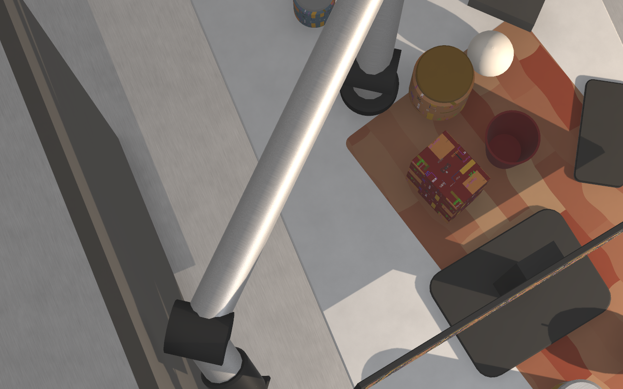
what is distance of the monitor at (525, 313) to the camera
2.18 m.
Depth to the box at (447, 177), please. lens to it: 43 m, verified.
I think there's been a mix-up: it looks like 2.06 m, not 43 m.
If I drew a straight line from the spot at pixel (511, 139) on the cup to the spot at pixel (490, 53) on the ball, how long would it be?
0.13 m.
